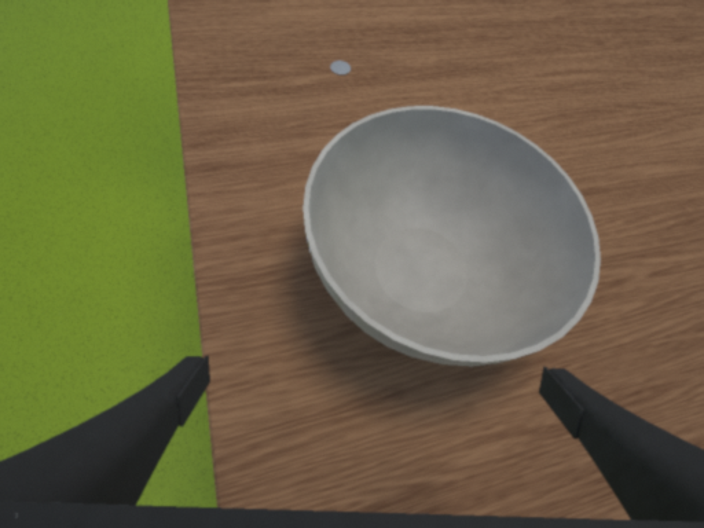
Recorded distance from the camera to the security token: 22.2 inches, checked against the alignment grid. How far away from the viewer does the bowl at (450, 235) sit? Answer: 12.2 inches
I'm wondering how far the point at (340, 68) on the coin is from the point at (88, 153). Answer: 43.5 inches
